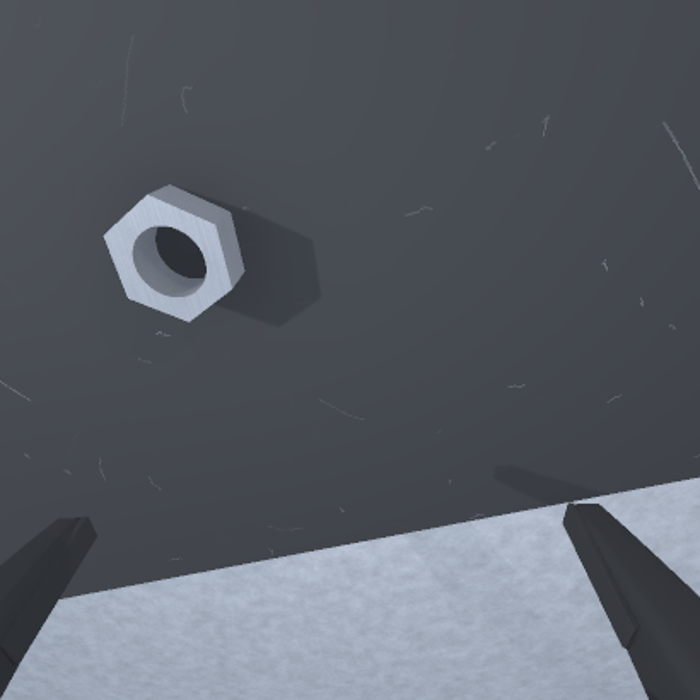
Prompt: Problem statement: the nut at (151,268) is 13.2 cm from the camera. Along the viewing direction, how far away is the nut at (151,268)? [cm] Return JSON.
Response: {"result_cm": 13.2}

